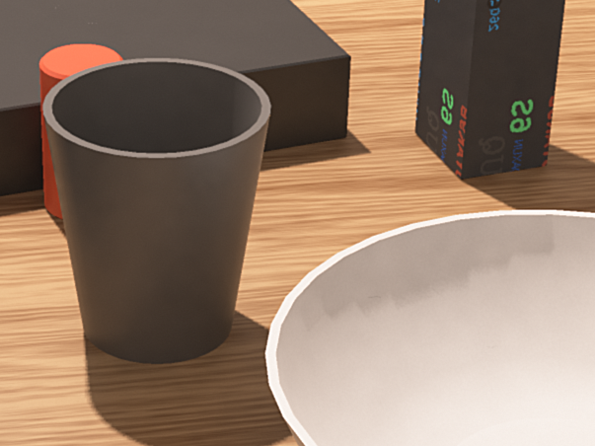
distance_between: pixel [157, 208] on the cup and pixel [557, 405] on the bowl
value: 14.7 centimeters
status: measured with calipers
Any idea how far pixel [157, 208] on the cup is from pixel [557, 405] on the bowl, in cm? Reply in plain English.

It comes to 14.7 centimeters.

